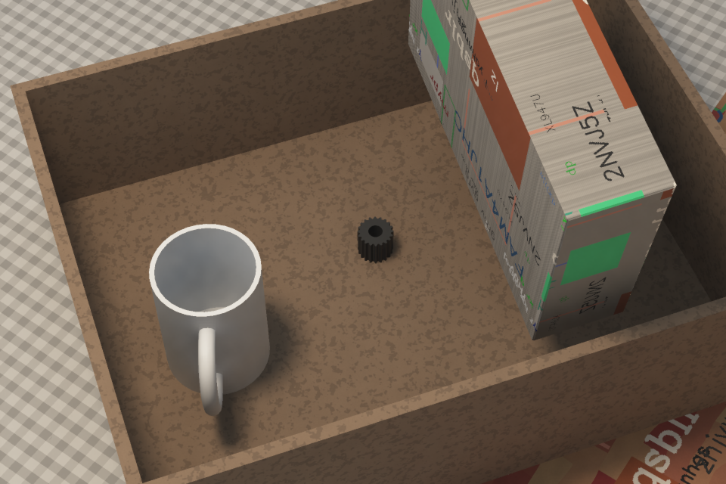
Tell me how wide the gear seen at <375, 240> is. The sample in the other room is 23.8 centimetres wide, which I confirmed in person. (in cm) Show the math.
Distance ≈ 95.6 cm
Endpoints: (358, 240), (392, 240)
Span in pixels = 392 - 358 = 34 px
Focal length ≈ 1460 px
True span = distance × span in pixels / focal length = 95.6 × 34 / 1460 = 2.2 cm
